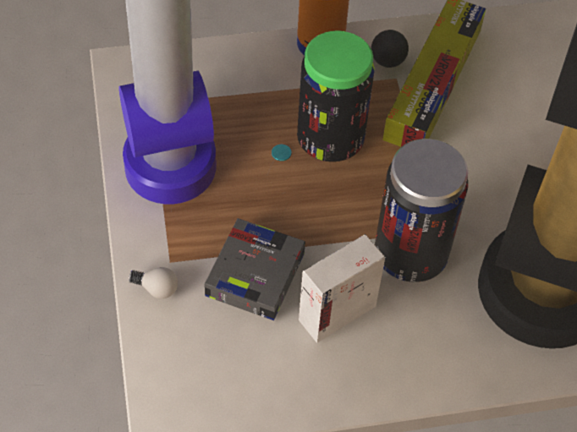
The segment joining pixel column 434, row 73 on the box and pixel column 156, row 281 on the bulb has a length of 393mm.
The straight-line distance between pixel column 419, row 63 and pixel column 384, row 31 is 59mm.
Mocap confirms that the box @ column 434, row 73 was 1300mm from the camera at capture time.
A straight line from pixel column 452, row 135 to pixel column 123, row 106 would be 372mm long.
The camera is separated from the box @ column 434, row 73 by 1300mm.
